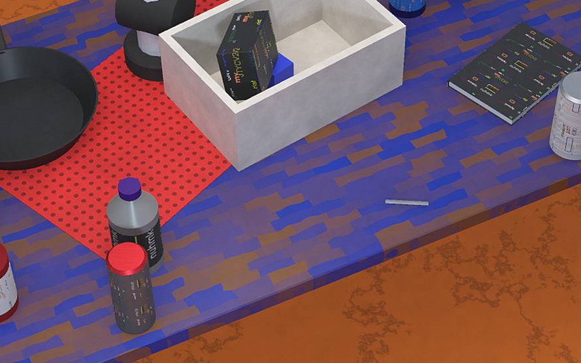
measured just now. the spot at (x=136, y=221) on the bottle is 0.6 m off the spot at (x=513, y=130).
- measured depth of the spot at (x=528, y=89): 2.16 m
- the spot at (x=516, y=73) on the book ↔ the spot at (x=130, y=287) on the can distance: 0.73 m
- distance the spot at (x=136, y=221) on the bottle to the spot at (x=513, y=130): 0.6 m
